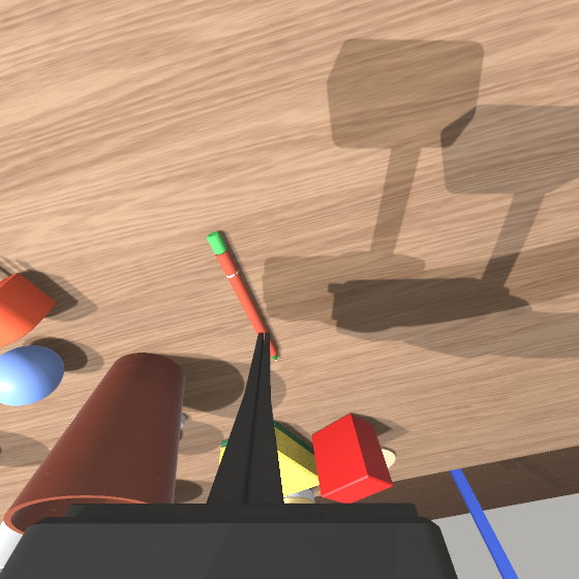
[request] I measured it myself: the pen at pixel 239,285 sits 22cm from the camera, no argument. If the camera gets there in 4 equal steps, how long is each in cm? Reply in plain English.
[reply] Going by the figure you gave, it's 5.5 cm.
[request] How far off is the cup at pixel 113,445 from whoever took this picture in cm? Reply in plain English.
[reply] Relative to the camera, the cup at pixel 113,445 sits at a depth of 19.1 cm.
